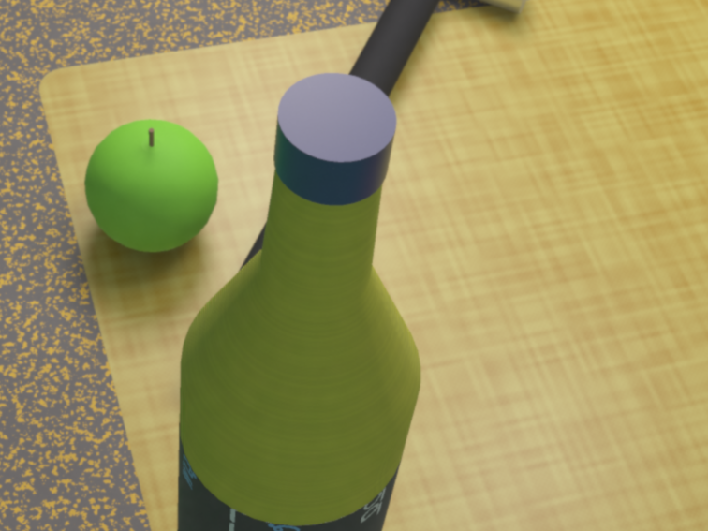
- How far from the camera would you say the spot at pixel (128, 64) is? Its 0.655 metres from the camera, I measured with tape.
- 0.655 metres
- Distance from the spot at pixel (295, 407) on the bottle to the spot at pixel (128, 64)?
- 0.337 metres
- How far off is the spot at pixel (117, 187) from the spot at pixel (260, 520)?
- 0.208 metres
